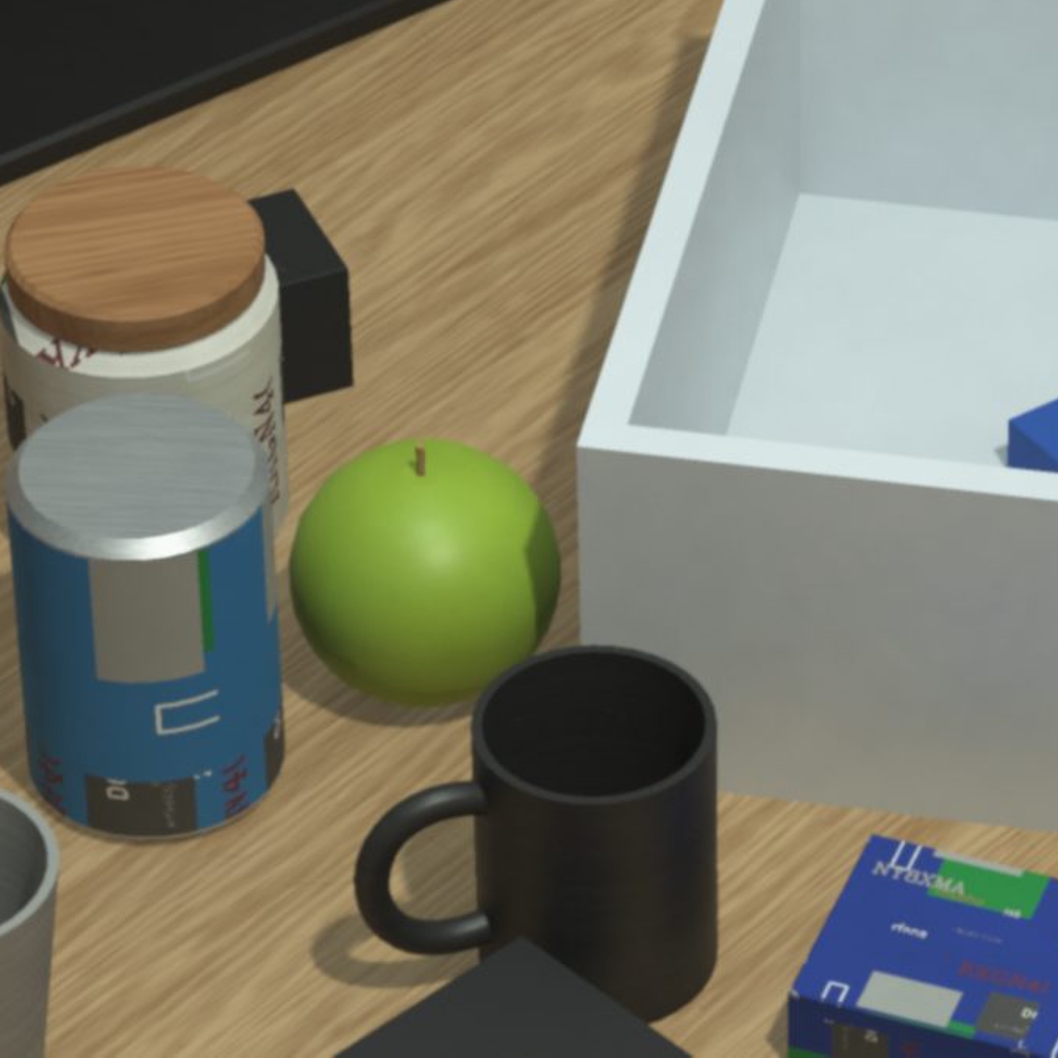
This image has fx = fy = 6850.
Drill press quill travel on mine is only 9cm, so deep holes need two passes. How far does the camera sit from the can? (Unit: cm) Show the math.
True size ≈ 12.7 cm
Edges: (130, 394), (167, 838)
Size in pixels = √((167 - 130)² + (838 - 394)²) = 446 px
Distance from the camera = focal length × true size / size in pixels = 6850 × 12.7 / 446 = 195.1 cm
